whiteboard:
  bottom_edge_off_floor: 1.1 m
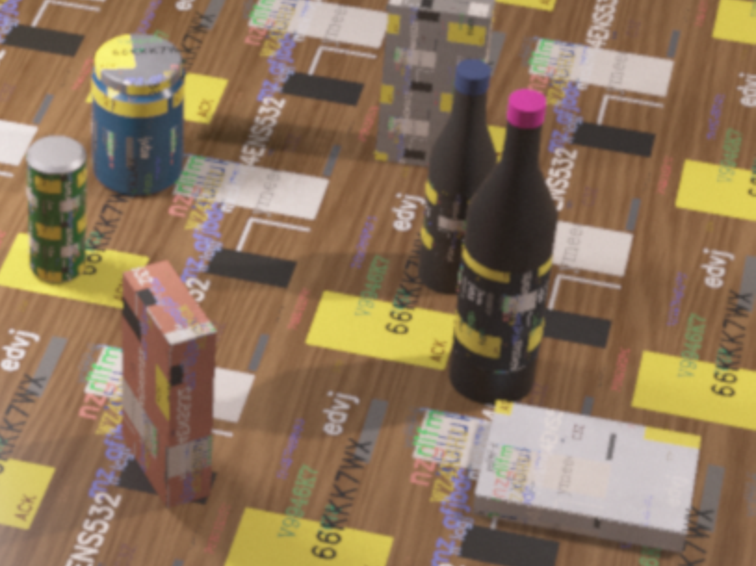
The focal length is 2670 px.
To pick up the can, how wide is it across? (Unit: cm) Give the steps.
Distance ≈ 239.4 cm
Endpoints: (29, 210), (87, 208)
Span in pixels = √((87 - 29)² + (210 - 208)²) = 58 px
Real span = distance · span in pixels / focal length = 239.4 · 58 / 2670 = 5.2 cm
